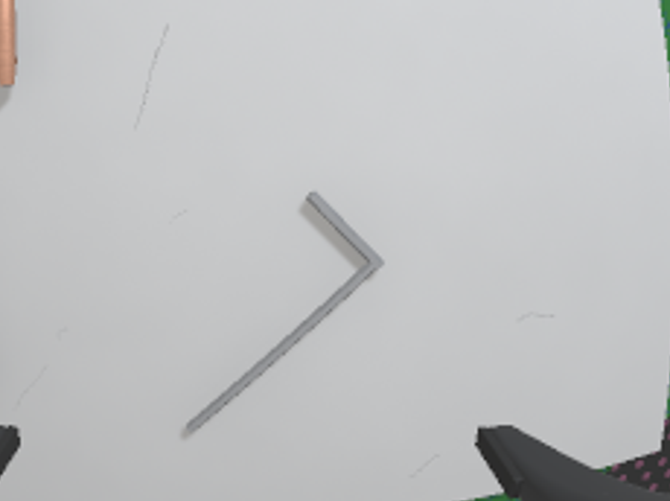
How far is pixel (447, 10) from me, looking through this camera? 6.9 in.
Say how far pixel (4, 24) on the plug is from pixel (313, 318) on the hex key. 5.2 in.
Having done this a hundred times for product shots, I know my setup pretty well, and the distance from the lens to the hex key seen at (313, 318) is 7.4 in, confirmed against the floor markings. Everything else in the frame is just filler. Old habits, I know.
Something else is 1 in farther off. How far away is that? 8.4 in.
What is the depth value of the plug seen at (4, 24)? 6.1 in.
